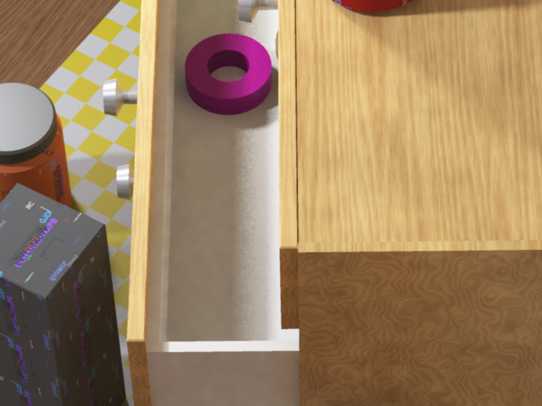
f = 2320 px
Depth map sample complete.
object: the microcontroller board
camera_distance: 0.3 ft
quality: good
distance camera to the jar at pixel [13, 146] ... 5.7 ft
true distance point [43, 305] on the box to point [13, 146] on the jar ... 0.8 ft
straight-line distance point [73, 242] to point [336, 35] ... 0.7 ft
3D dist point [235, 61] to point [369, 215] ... 1.2 ft
